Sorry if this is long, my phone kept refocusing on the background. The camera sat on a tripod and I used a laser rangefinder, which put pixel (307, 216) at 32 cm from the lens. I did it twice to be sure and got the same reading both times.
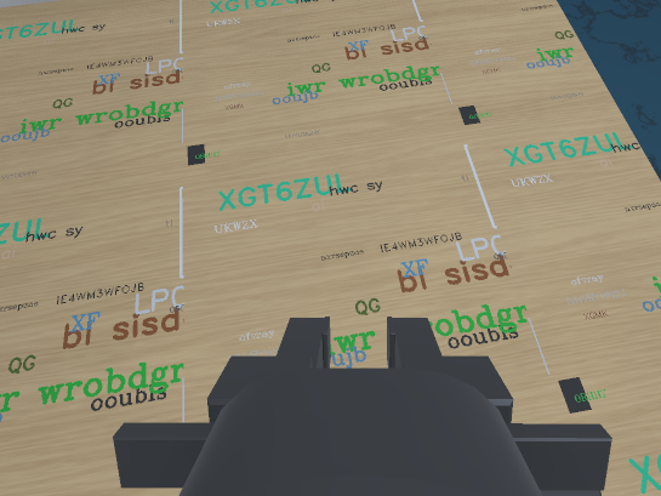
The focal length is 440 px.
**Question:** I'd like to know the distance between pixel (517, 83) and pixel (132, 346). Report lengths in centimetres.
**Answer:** ~35.4 cm.

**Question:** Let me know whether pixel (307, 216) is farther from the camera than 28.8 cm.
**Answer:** Yes.

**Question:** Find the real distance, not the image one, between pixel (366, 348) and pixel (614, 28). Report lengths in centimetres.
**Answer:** ~175.7 cm.

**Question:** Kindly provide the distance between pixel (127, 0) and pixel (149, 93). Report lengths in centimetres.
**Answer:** ~13 cm.

